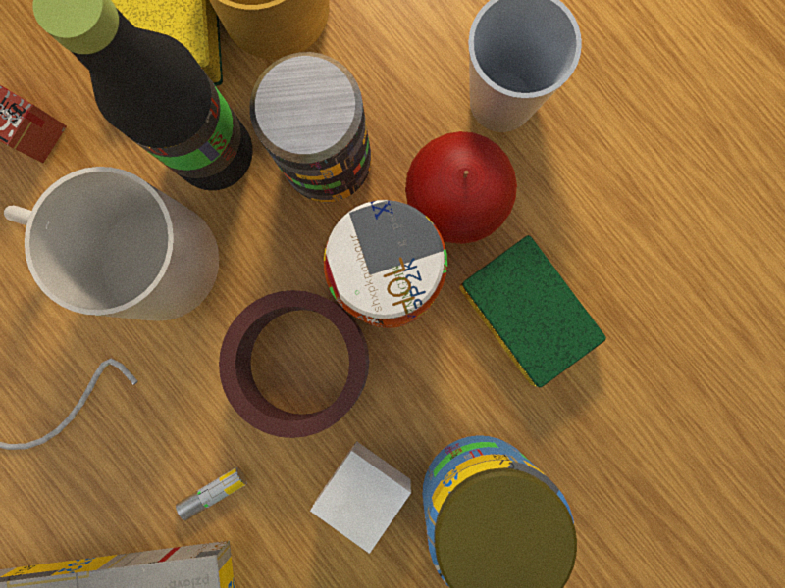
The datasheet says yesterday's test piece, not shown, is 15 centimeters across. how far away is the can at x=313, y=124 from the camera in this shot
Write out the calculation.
Real size: about 6.2 cm
Edges: (258, 136), (365, 119)
Size in the image = sqrt((365 - 258)^2 + (136 - 119)^2) = 108 px
Focal length: about 710 px
Depth = focal length * real size / size in the image = 710 * 6.2 / 108 = 40.8 cm
